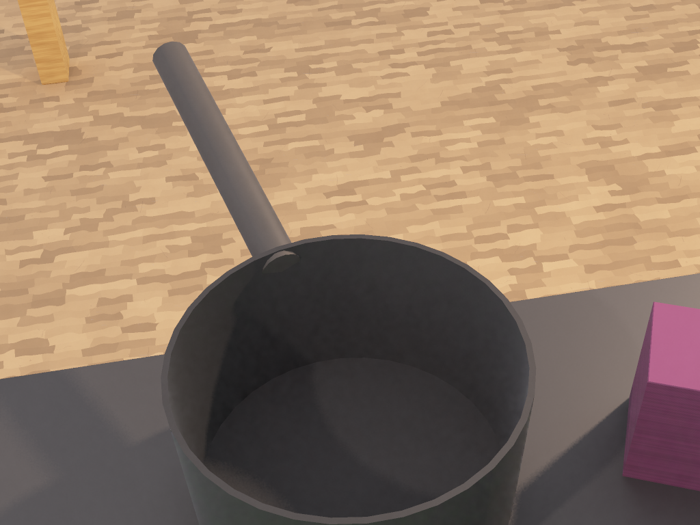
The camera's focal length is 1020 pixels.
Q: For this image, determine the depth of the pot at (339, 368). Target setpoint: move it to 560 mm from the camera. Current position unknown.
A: ~581 mm.
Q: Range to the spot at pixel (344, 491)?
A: ~522 mm.
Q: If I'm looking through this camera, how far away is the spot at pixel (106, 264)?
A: ~1834 mm.
